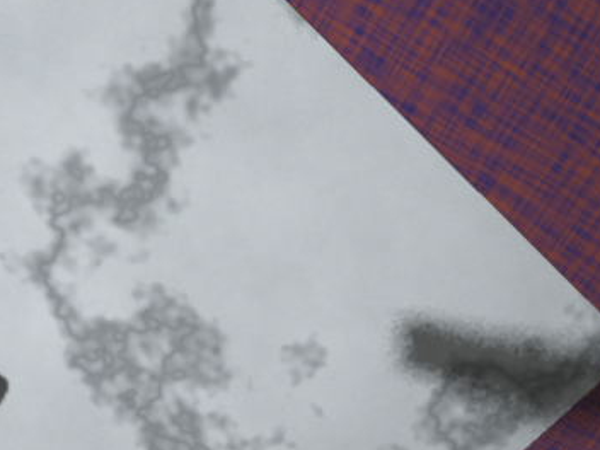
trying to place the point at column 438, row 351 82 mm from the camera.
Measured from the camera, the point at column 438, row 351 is 251 mm away.
